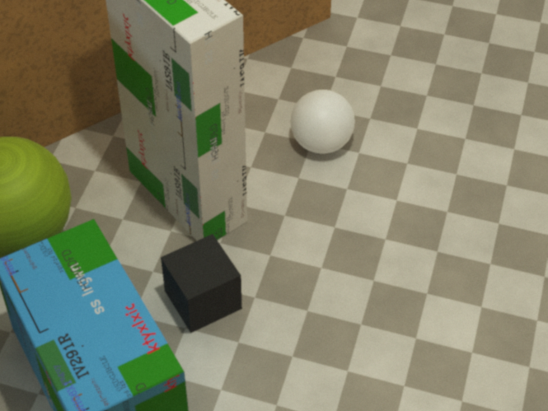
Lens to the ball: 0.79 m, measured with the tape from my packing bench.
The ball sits 0.79 m from the camera.
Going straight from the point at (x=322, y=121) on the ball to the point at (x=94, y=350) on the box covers 0.248 m.
